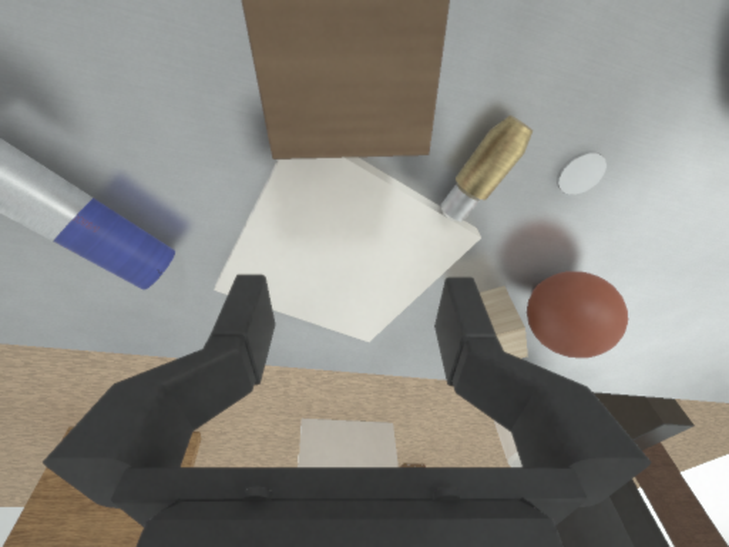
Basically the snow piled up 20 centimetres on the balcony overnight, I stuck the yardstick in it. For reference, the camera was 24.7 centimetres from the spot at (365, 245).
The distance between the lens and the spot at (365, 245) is 24.7 centimetres.
